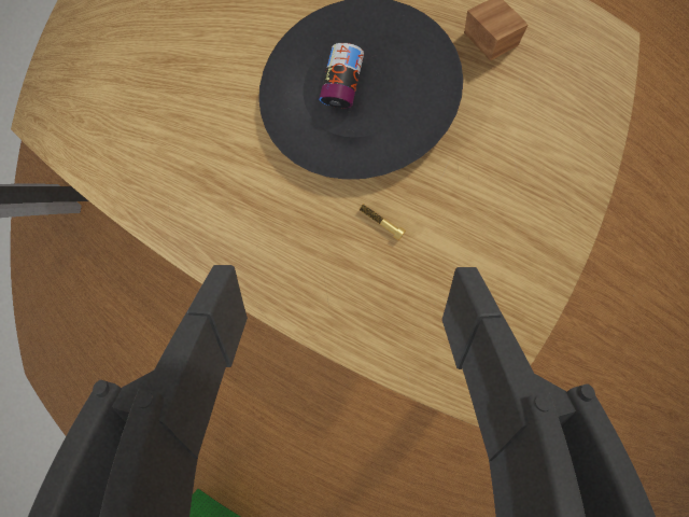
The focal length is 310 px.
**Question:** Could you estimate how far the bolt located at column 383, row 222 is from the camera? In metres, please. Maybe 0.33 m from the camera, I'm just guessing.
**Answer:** 0.288

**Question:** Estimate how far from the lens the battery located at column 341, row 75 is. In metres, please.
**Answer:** 0.253

